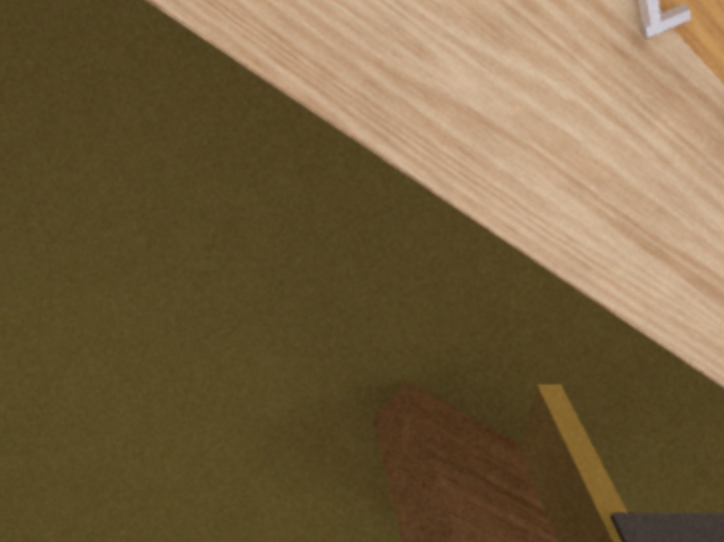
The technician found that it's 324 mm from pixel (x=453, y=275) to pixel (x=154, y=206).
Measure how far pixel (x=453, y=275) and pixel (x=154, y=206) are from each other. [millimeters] 324 mm.
